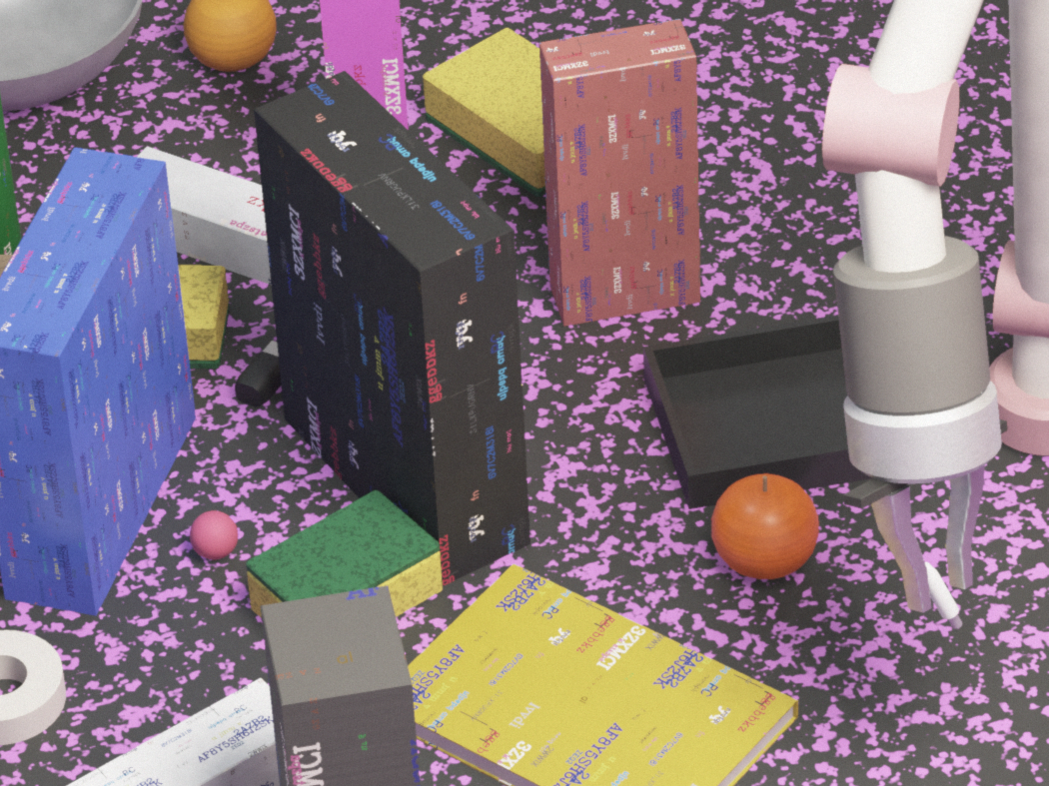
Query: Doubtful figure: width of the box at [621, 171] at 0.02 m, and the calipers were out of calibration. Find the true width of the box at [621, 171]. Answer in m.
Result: 0.09
